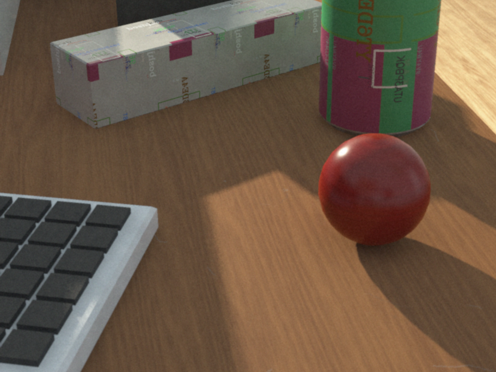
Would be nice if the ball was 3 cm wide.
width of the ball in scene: 5 cm
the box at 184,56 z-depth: 57 cm
